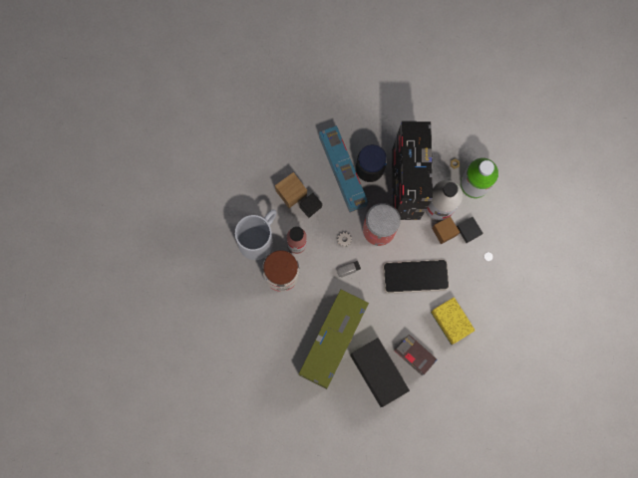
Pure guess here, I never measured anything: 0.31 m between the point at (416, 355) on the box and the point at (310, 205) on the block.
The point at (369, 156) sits 2.09 m from the camera.
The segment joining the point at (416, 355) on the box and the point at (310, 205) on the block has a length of 0.4 m.
